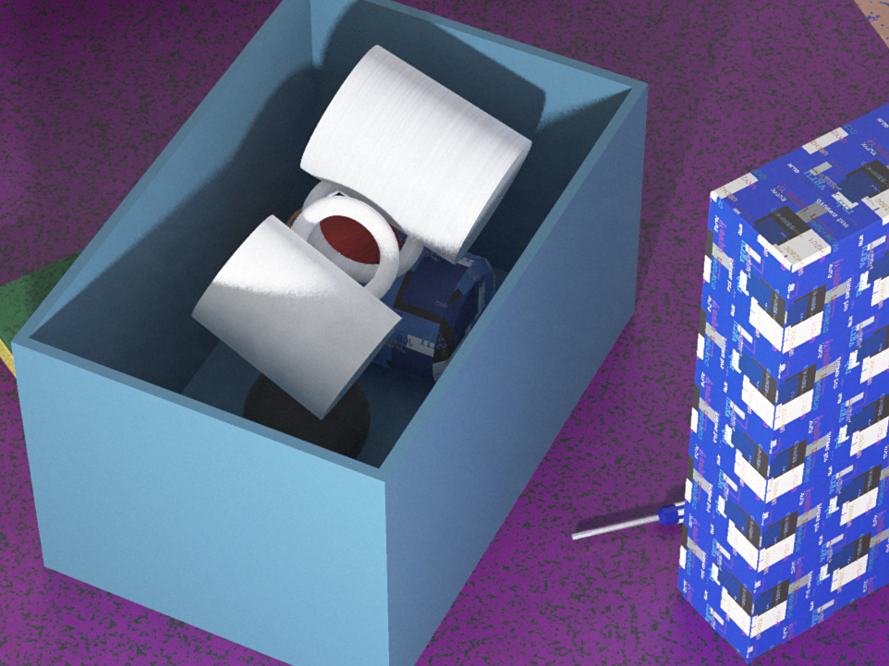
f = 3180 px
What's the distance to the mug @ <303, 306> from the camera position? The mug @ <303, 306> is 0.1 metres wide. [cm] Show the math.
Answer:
True size ≈ 10.0 cm (your figure)
Endpoints: (249, 236), (384, 344)
Apparent size = sqrt((384 - 249)^2 + (344 - 236)^2) = 173 px
Depth = focal length * true size / apparent size = 3180 * 10.0 / 173 = 183.8 cm
